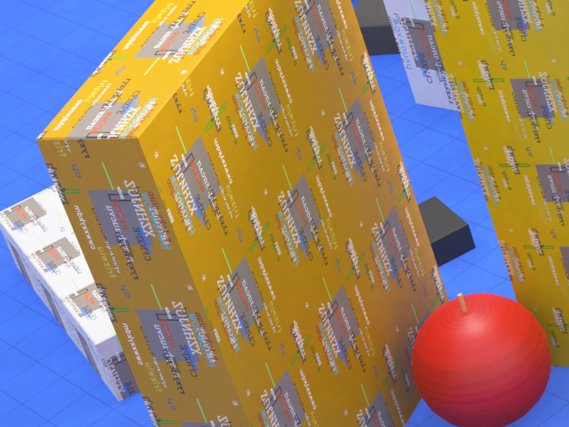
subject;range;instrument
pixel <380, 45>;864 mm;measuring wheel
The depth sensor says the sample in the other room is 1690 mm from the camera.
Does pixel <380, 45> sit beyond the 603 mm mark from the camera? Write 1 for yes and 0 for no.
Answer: 1
